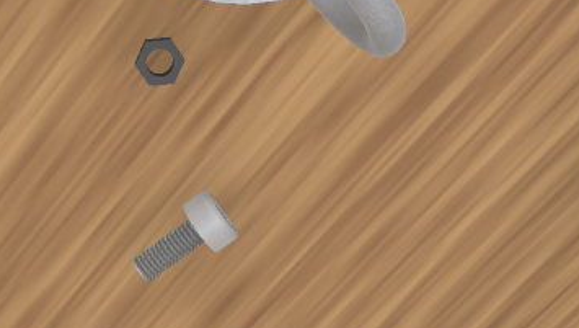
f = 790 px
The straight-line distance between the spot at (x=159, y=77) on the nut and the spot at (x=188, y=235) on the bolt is 61 mm.
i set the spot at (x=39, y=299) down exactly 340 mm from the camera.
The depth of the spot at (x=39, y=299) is 340 mm.
